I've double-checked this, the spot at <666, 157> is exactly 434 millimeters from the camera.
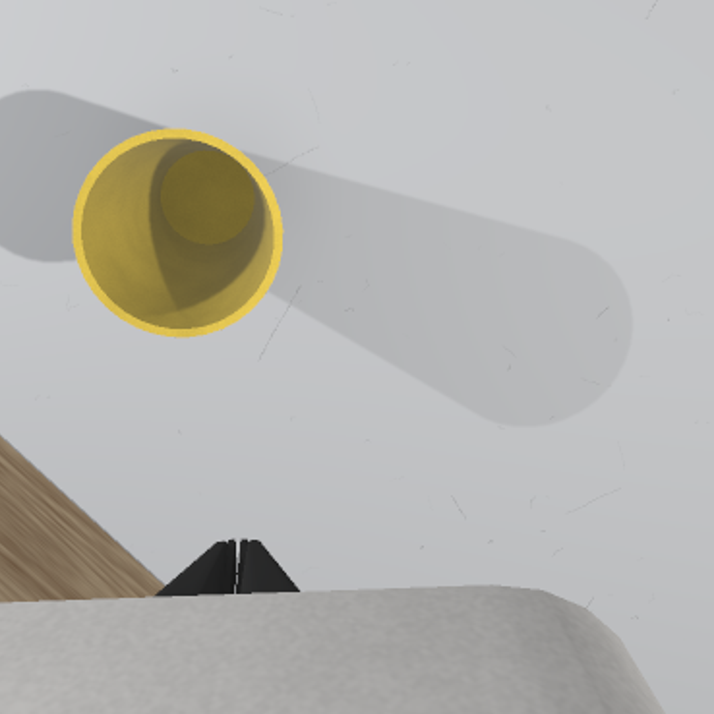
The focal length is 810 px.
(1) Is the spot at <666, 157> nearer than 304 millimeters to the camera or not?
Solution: No.
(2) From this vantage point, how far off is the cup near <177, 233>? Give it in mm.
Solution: 418 millimeters.
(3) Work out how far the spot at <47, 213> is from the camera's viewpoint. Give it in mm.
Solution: 414 millimeters.
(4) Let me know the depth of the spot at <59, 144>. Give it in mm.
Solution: 404 millimeters.
